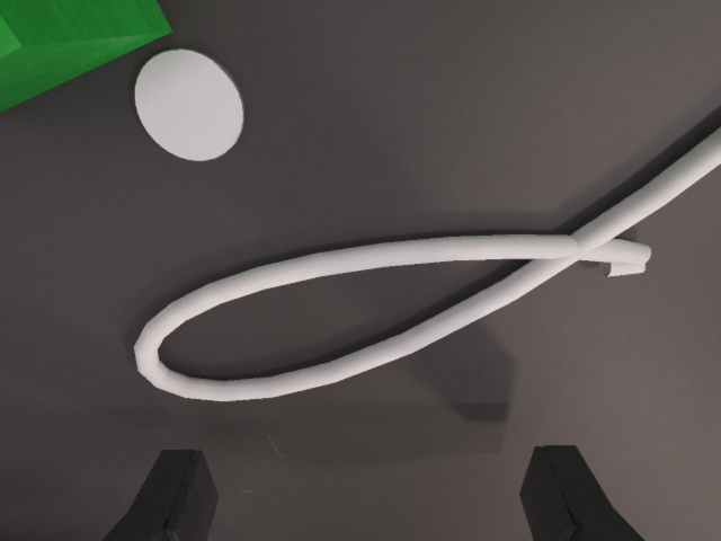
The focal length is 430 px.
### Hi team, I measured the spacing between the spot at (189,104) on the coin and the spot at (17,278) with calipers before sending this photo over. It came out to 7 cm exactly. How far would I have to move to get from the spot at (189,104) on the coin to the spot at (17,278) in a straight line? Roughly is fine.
7 cm

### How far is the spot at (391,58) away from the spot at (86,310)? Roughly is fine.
I get 10 cm.

